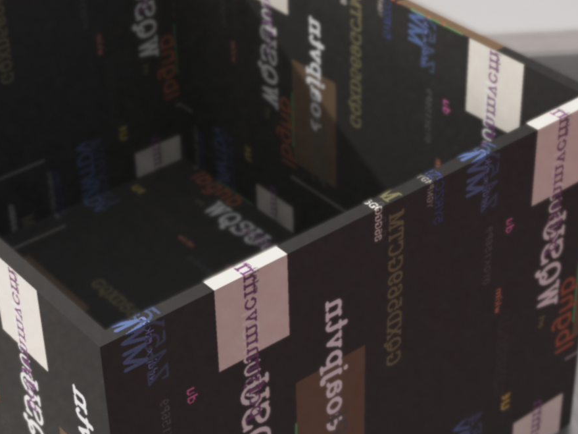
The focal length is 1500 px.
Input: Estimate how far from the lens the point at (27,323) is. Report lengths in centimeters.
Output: 22.2 cm
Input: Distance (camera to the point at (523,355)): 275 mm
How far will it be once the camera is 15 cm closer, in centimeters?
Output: 12.5 cm
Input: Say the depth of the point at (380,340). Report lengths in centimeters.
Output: 24.4 cm
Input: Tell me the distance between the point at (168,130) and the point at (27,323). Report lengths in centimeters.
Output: 15.2 cm
